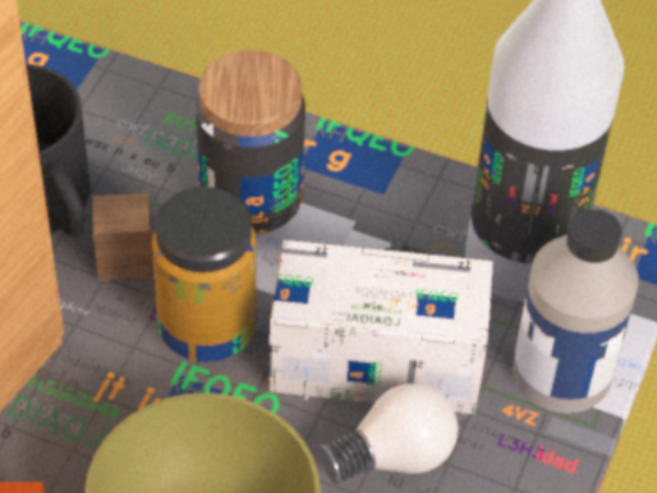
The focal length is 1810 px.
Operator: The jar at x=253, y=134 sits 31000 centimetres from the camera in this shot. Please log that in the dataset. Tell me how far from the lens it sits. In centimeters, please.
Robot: About 115.1 centimetres, going by the photo. Is 31000 centimetres a typo?
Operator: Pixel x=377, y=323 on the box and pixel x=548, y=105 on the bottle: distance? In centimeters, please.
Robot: Approx. 16.4 centimetres
